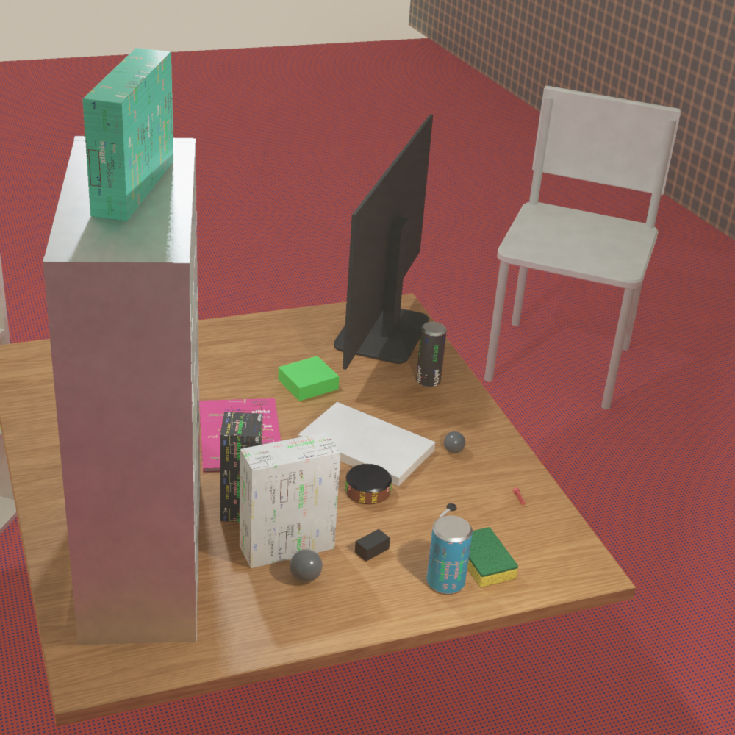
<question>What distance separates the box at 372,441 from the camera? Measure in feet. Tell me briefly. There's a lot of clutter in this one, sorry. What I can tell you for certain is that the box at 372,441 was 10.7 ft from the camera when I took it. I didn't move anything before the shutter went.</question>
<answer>Depth: 10.7 ft.</answer>
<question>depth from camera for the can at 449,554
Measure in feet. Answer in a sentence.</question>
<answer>That's 9.1 ft.</answer>
